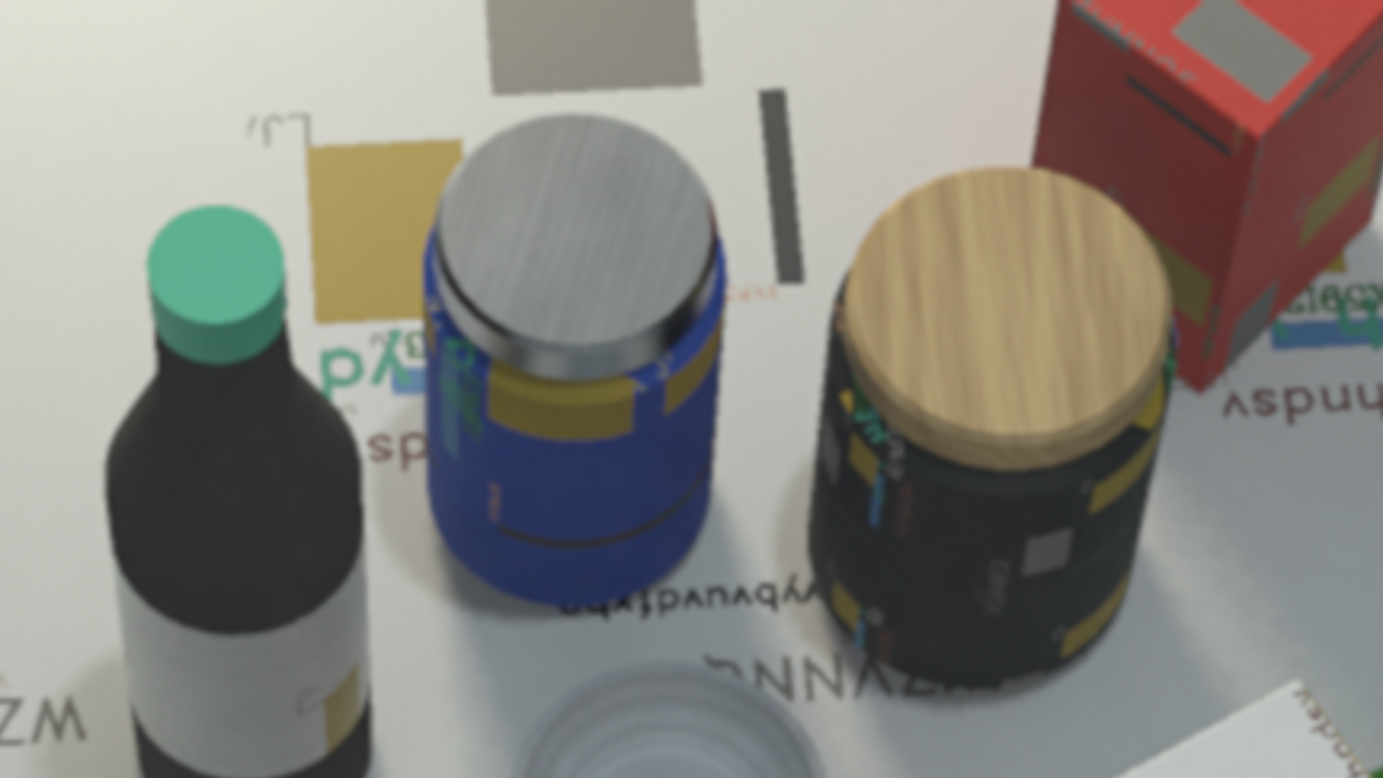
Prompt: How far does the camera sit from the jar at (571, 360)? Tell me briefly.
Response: About 4 ft.

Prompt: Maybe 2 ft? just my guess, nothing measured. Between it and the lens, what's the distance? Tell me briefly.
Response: Around 4 ft.

